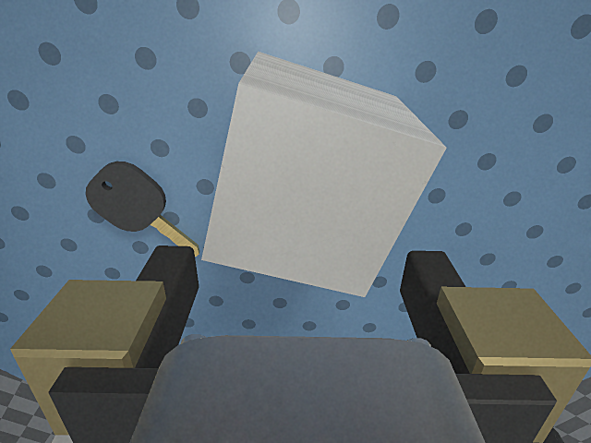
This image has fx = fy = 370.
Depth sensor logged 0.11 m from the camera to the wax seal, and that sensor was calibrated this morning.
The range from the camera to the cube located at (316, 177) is 0.09 m.
